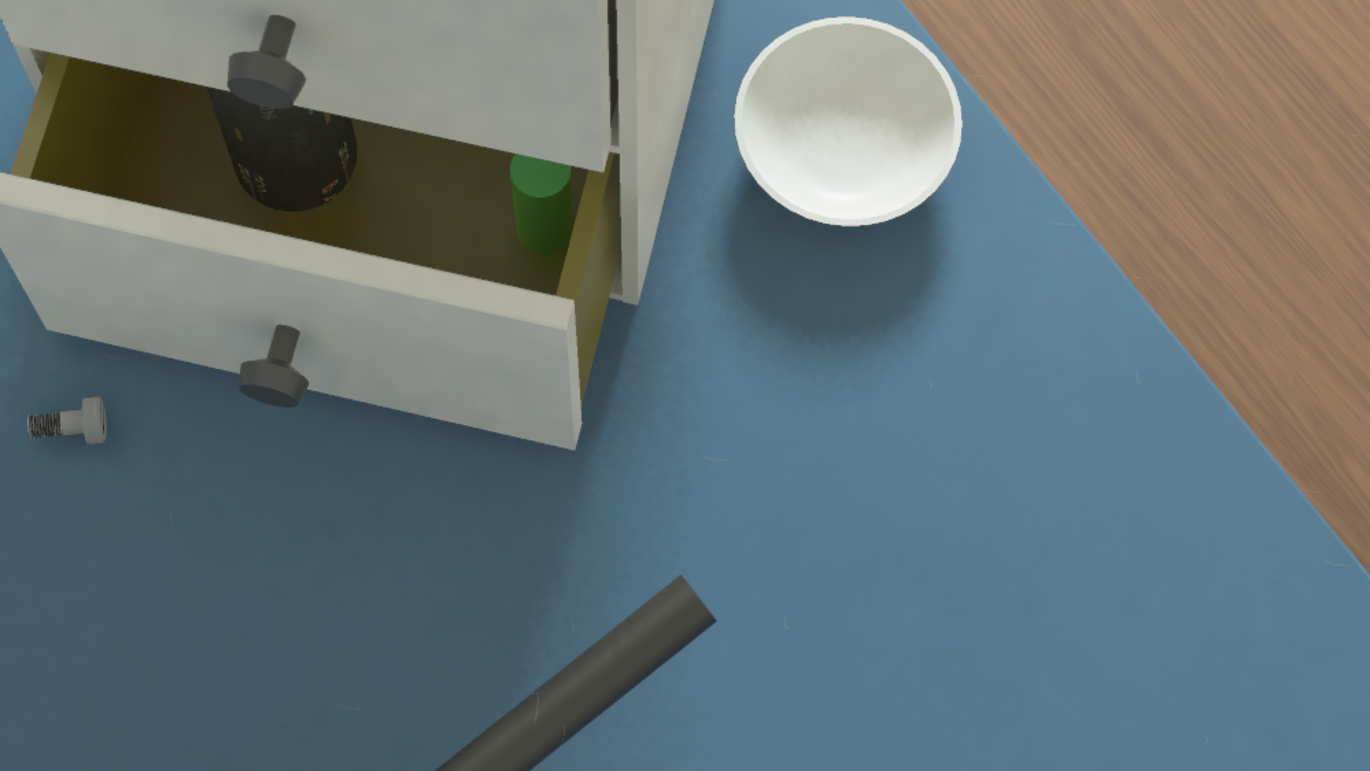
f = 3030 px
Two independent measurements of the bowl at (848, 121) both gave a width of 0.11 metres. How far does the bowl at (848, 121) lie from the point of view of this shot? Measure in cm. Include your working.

True size = 11.0 cm (given)
Endpoints: (771, 43), (926, 198)
Size in the image = √((926 - 771)² + (198 - 43)²) = 219 px
Distance = focal length × true size / size in the image = 3030 × 11.0 / 219 = 152.2 cm
